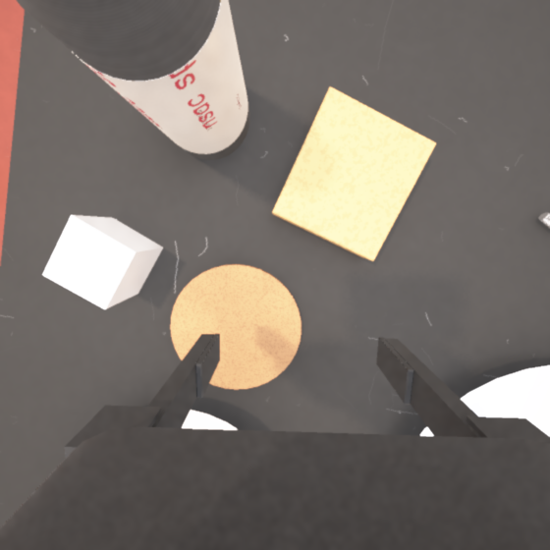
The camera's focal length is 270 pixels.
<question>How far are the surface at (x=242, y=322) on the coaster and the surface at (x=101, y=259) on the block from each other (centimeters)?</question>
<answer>Roughly 9.4 centimetres</answer>
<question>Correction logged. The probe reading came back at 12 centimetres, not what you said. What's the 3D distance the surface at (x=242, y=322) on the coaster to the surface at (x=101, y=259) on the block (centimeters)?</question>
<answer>12 centimetres</answer>
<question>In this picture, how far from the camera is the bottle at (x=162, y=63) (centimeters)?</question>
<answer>Roughly 9.8 centimetres</answer>
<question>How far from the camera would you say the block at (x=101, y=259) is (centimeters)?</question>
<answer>Roughly 19 centimetres</answer>
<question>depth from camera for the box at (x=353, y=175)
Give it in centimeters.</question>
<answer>Roughly 20.4 centimetres</answer>
